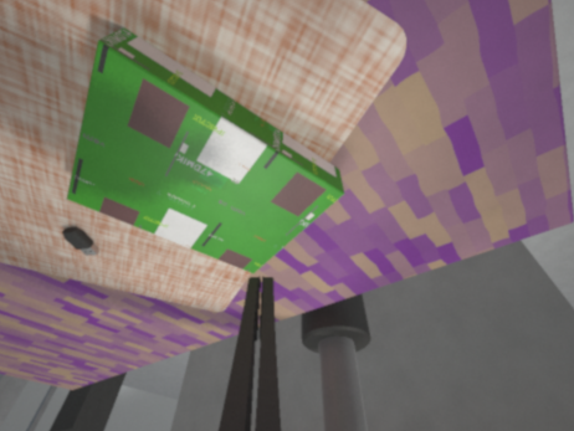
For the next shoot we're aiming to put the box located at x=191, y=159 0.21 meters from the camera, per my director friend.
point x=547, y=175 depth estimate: 0.198 meters
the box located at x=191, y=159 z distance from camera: 0.159 meters
